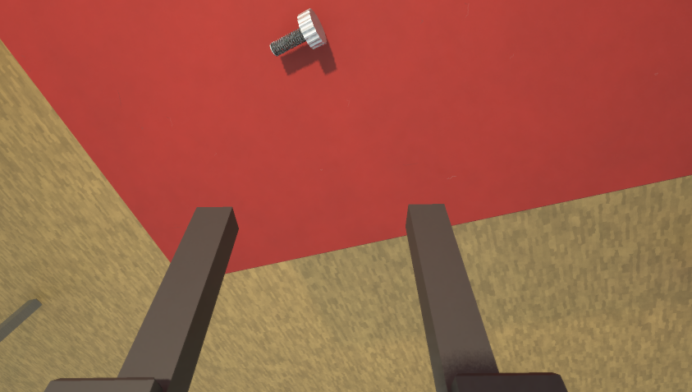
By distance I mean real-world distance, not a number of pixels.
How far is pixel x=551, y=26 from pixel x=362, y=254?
1273 millimetres
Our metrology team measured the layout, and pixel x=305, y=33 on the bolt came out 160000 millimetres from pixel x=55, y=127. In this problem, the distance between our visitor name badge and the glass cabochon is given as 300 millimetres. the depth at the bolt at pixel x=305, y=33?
232 millimetres
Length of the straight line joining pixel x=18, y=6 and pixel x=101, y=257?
1722 millimetres
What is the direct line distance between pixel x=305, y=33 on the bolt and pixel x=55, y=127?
It looks closer to 1544 millimetres, so I'd double-check that 160000 millimetres.
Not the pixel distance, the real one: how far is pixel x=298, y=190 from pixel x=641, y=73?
270 millimetres
